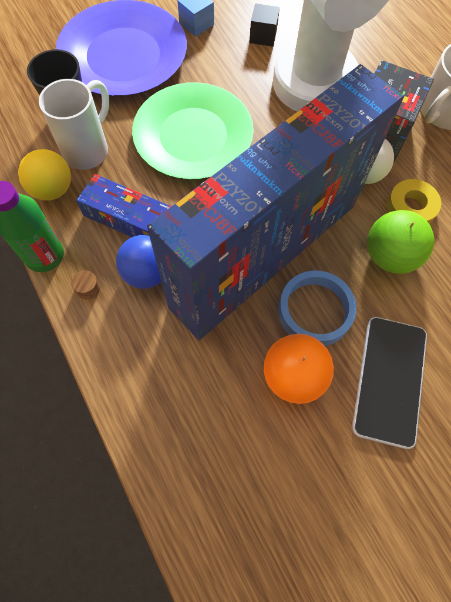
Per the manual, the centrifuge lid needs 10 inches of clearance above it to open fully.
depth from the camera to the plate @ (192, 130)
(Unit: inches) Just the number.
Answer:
28.9
